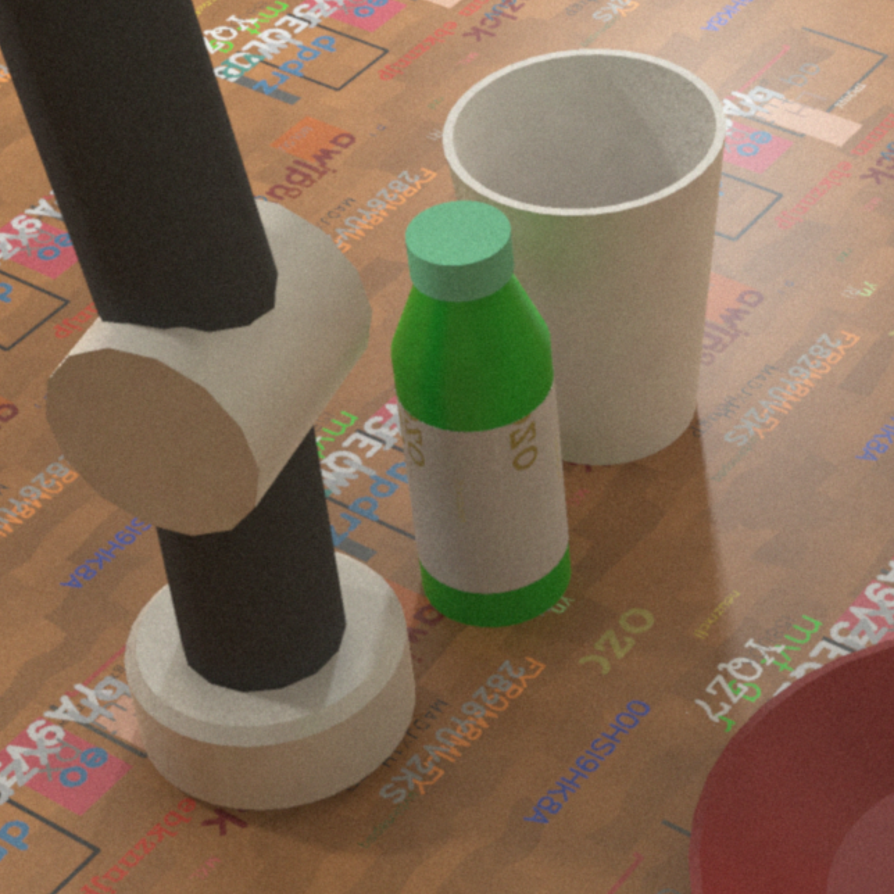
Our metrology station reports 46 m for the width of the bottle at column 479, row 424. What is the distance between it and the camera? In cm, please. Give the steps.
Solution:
46 m can't be right, so I'll go by the picture.
Actual span ≈ 4.6 cm
Opposite edges: (399, 421), (556, 406)
Span in the image = √((556 - 399)² + (421 - 406)²) = 158 px
Focal length ≈ 2870 px
Depth = focal length × actual span / span in the image = 2870 × 4.6 / 158 = 83.6 cm
